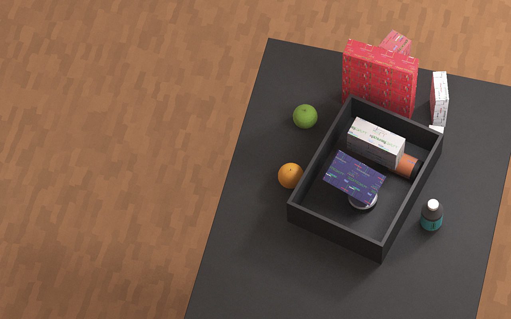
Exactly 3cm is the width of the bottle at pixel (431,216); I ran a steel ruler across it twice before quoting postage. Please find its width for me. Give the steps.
Real span ≈ 3.0 cm (your figure)
So the width is 3.0 cm.
